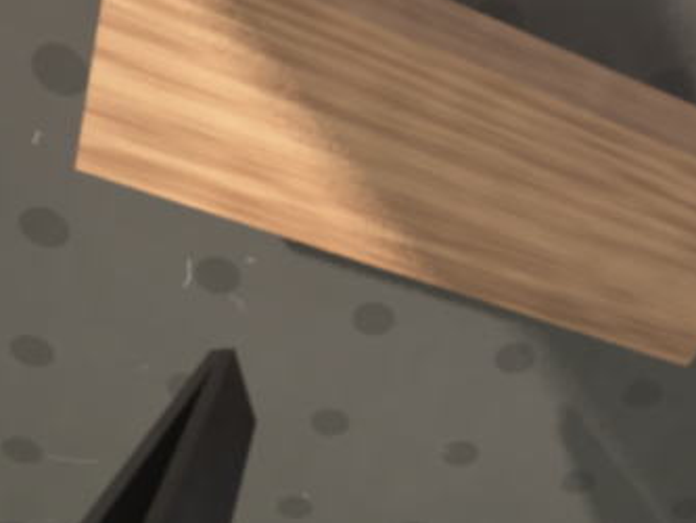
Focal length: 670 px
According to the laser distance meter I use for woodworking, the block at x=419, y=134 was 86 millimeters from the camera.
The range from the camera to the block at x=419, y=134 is 86 millimeters.
